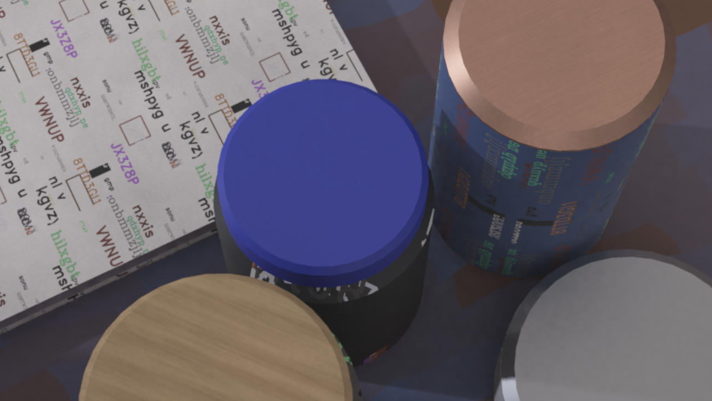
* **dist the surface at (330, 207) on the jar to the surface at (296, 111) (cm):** 3
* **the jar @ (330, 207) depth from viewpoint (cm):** 42
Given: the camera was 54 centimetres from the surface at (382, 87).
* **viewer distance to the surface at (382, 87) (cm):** 54
